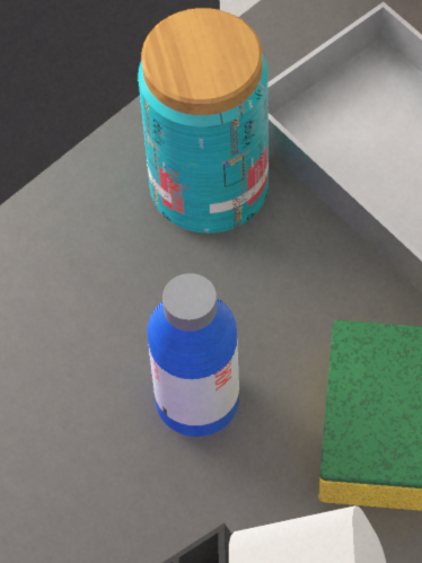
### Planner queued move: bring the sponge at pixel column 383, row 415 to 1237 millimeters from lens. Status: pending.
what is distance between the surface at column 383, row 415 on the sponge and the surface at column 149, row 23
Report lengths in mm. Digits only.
852

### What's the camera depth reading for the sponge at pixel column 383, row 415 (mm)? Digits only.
1095

